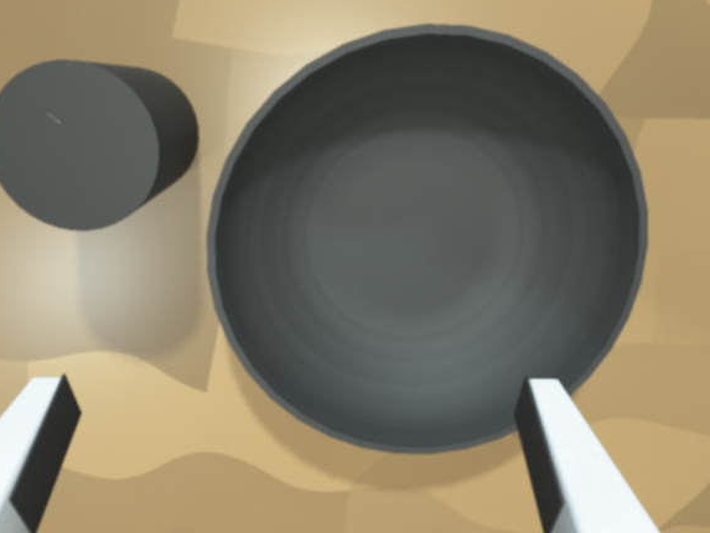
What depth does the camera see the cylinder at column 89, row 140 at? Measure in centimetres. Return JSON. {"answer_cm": 17.9}
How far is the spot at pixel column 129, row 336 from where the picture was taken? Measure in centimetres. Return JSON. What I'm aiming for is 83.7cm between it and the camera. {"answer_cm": 26.9}
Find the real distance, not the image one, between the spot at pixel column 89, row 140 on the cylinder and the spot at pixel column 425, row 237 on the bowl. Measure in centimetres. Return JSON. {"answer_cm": 13.6}
